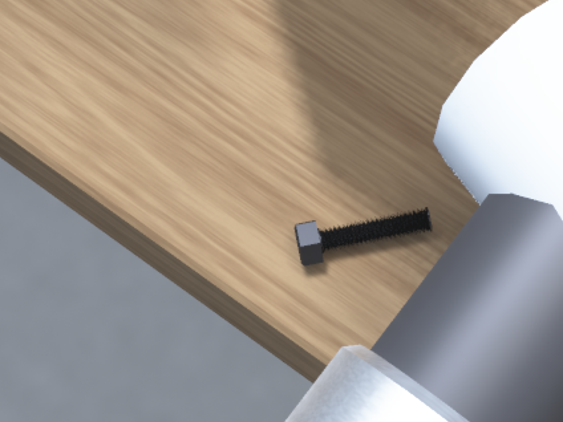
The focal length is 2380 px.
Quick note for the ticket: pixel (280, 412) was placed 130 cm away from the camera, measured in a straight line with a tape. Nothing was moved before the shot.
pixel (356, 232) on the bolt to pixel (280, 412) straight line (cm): 72.2
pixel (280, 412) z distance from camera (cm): 130
